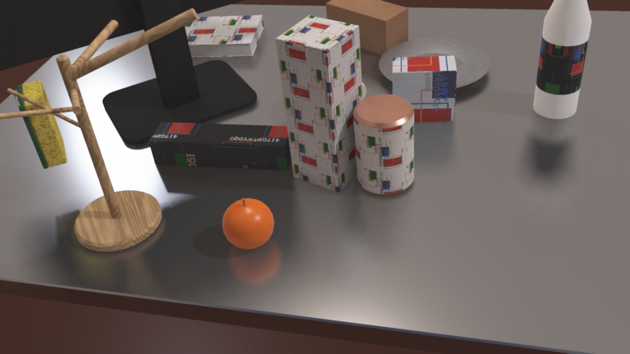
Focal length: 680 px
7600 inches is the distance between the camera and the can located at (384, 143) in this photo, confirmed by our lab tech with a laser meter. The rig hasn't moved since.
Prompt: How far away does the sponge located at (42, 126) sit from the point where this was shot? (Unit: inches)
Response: Roughly 33.7 inches from the viewpoint.

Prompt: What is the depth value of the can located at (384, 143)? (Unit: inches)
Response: That 7600 inches doesn't fit this picture. I'd estimate 32.3 inches.

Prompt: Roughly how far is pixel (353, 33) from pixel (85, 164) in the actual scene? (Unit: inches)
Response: ~17.6 inches

